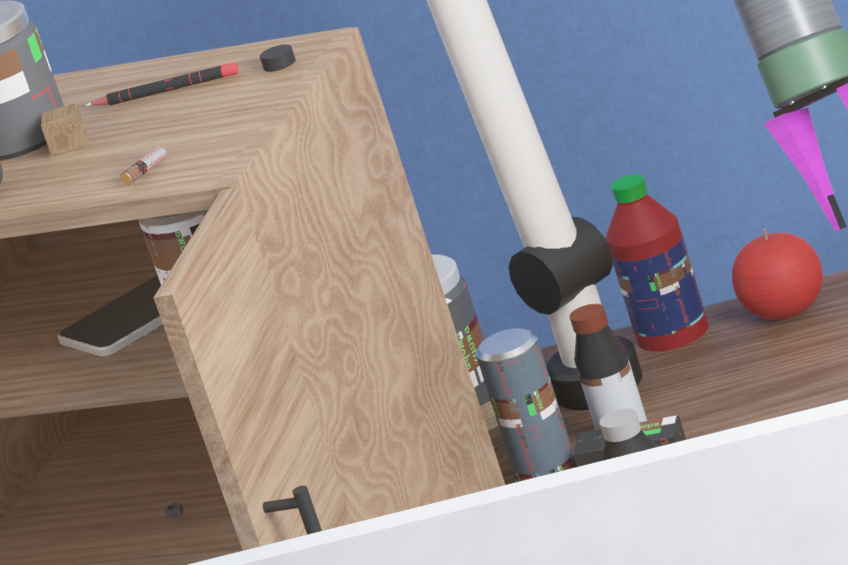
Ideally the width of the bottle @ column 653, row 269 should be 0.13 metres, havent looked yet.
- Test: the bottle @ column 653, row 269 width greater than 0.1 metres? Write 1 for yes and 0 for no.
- 0
